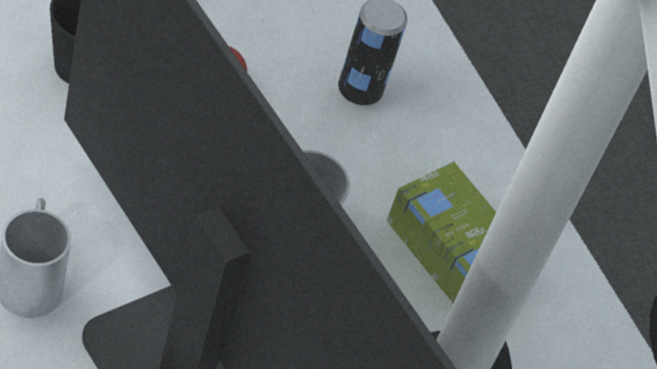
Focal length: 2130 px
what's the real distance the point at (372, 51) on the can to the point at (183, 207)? A string stretched from the point at (372, 51) on the can to the point at (183, 207) would measure 0.4 m.
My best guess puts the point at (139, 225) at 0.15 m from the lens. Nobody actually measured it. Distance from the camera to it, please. The camera sees the point at (139, 225) at a depth of 2.13 m.
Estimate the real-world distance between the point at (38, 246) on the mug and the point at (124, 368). Between the point at (38, 246) on the mug and the point at (124, 368), the distance is 0.16 m.
